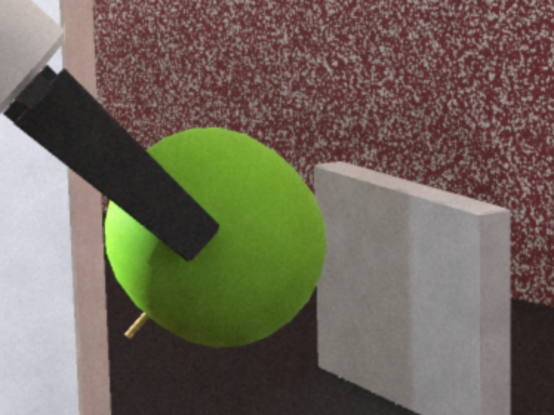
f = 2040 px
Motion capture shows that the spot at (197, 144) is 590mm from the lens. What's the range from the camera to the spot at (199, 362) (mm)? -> 3532mm
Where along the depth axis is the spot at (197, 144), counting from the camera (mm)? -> 590mm
